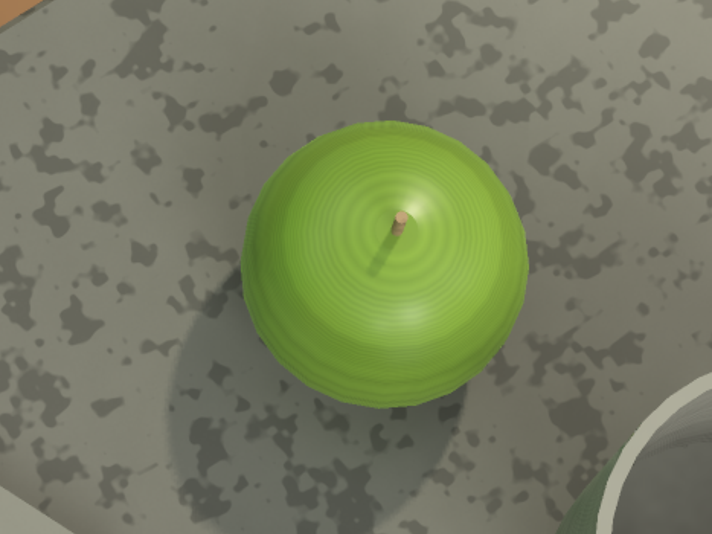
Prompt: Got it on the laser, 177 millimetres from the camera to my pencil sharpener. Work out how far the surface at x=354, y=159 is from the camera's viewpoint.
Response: 634 millimetres

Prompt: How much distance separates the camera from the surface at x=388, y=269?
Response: 625 millimetres

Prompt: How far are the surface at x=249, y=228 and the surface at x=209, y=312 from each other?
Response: 37 millimetres

